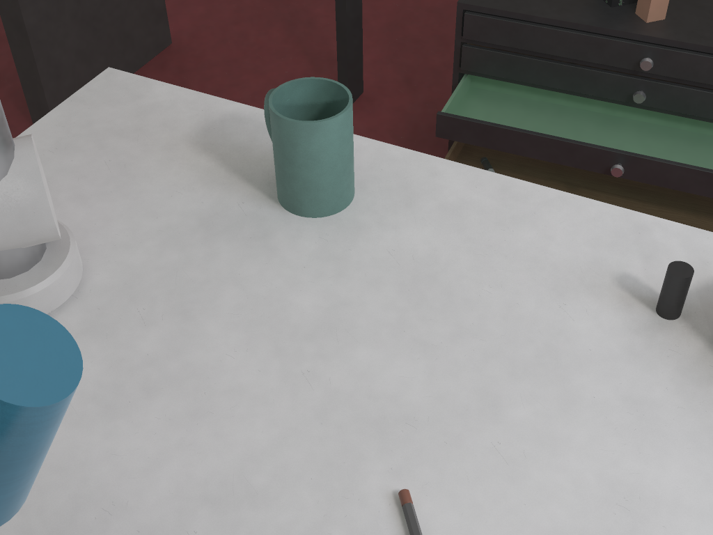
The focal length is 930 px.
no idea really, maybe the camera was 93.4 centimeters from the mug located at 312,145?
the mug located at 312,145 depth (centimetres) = 82.1
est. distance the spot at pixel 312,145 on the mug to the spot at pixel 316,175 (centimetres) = 3.3
